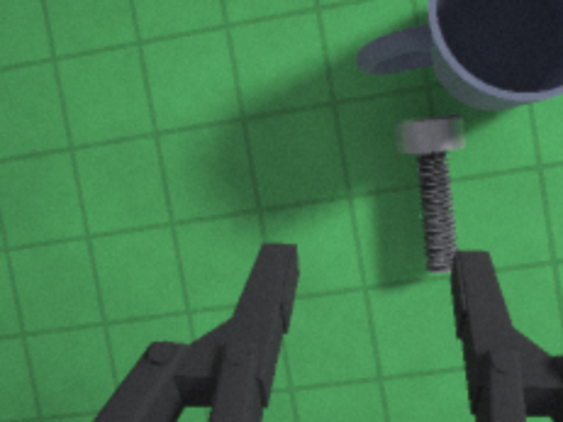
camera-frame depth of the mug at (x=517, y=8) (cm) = 25.3
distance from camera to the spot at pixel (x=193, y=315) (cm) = 34.8
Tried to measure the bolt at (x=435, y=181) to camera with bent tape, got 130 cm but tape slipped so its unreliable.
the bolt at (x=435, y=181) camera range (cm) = 26.2
